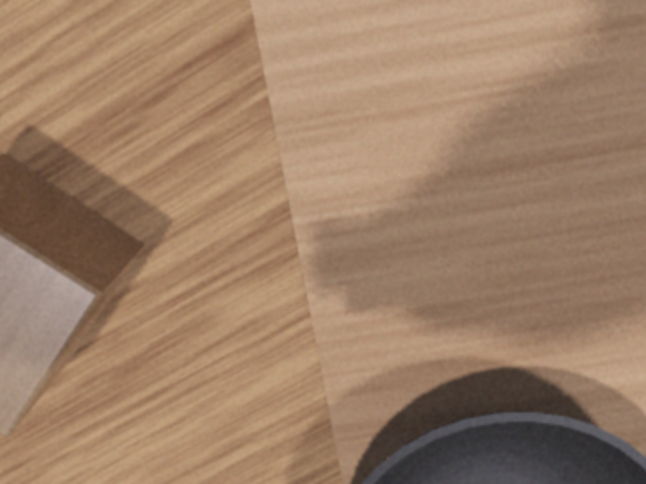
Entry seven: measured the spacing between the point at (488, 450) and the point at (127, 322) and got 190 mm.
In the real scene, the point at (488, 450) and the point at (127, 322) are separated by 190 mm, point to point.
